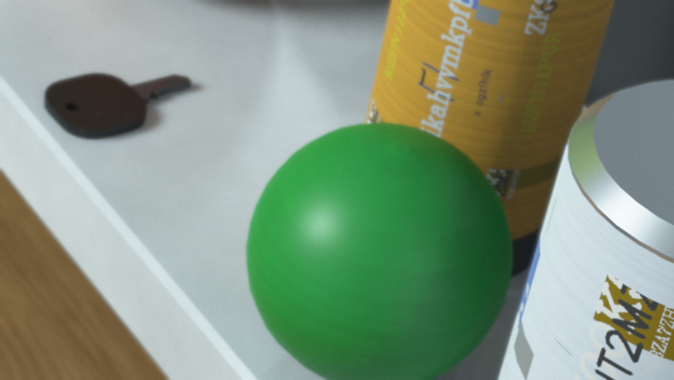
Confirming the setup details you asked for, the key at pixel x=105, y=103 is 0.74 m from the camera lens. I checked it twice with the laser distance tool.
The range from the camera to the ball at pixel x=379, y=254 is 0.59 m.
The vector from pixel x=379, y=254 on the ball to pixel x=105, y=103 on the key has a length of 0.19 m.
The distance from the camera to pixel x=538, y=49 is 0.64 m.
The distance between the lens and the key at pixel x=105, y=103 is 0.74 m.
